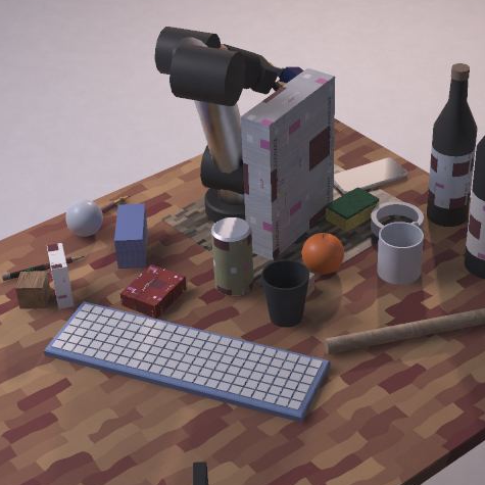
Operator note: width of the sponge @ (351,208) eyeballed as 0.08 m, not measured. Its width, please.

0.06 m.

